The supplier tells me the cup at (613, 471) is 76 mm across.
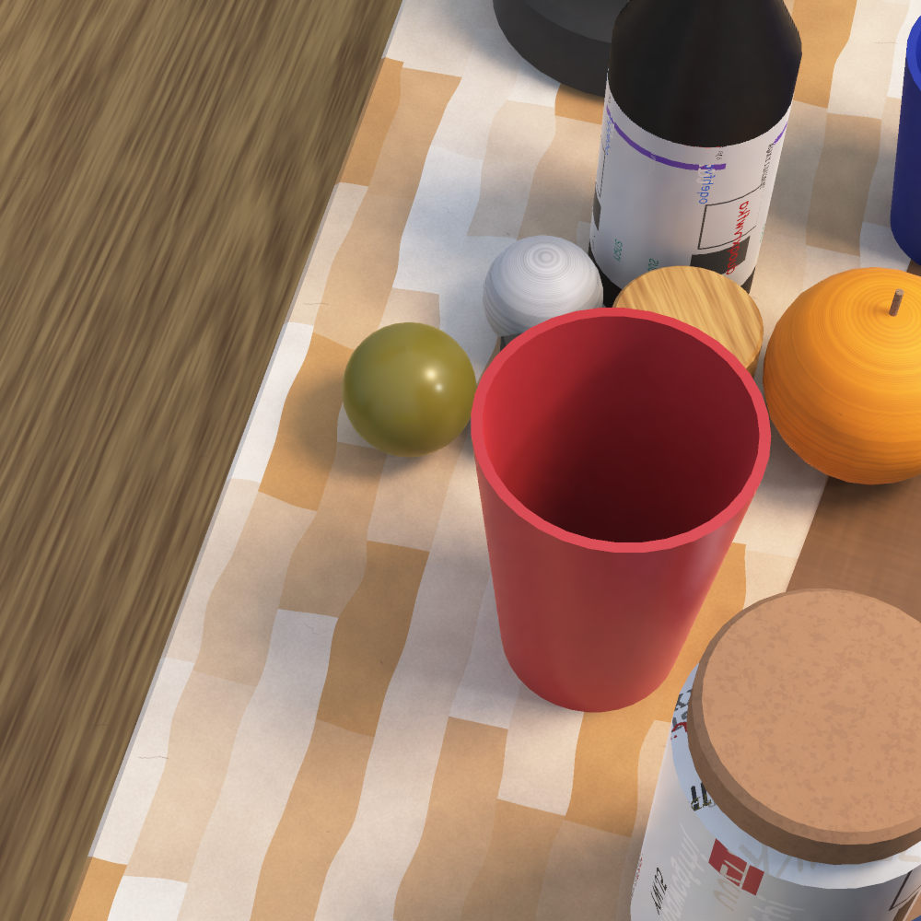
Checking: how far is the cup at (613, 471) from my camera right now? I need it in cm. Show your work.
Physical size ≈ 7.6 cm, as given
Edge pixels: (472, 443), (722, 562)
Apparent size = √((722 − 472)² + (562 − 443)²) = 277 px
Focal length ≈ 1990 px
Depth = focal length × physical size ÷ apparent size = 1990 × 7.6 ÷ 277 = 54.6 cm
